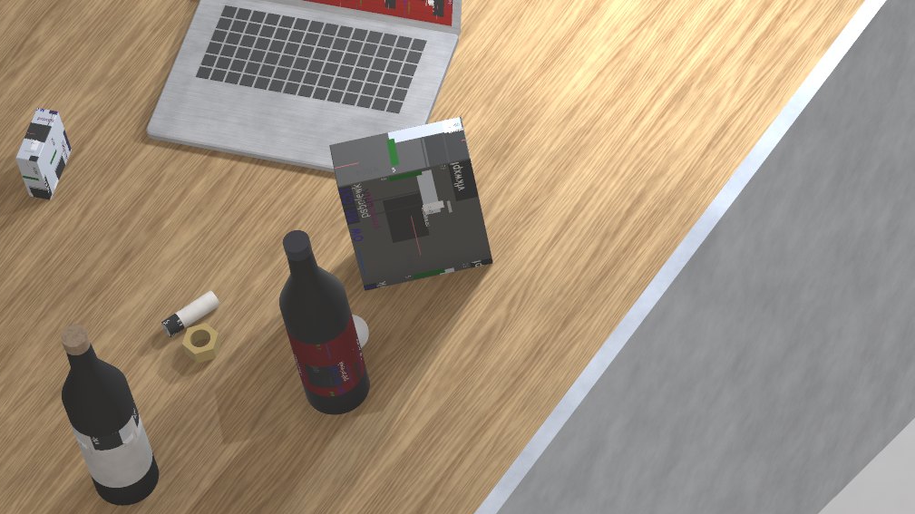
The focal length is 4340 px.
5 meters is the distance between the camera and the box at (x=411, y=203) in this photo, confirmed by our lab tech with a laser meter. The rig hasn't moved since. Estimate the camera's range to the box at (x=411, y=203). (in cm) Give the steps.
Depth = 500.0 cm (as stated)
There's nothing to calculate: the depth is 500.0 cm.
